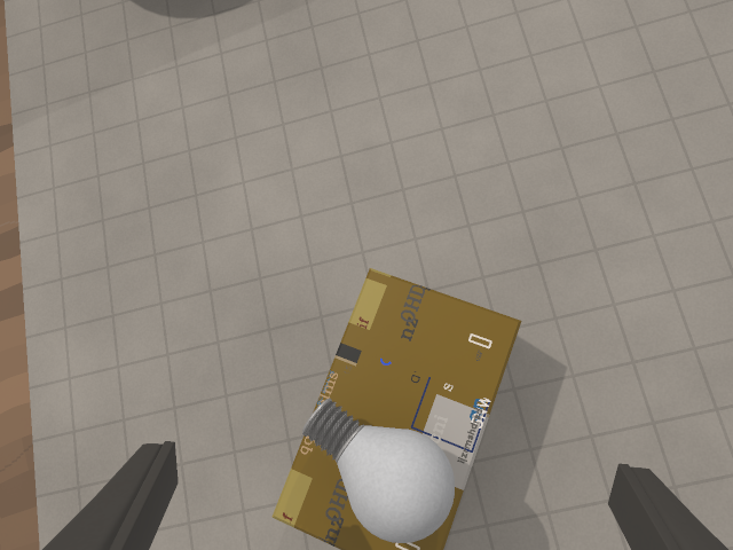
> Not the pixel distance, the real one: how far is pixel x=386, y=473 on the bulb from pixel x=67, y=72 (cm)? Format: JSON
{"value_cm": 20.9}
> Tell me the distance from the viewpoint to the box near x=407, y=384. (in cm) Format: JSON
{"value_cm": 16.4}
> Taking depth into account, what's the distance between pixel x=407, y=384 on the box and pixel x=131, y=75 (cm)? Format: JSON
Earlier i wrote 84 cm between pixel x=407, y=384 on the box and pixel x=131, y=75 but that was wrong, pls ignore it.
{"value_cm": 16.8}
